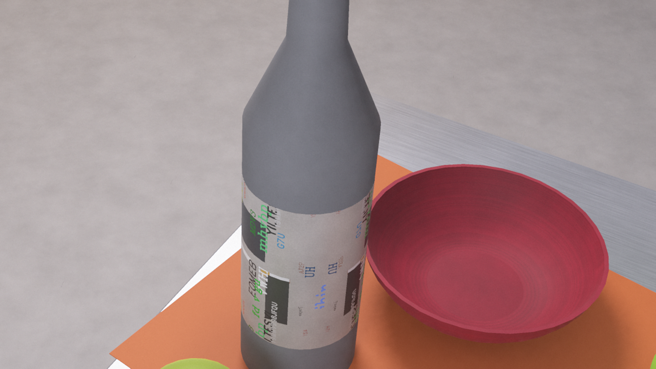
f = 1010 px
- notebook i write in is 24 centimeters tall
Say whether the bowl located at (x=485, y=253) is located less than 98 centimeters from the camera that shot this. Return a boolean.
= True
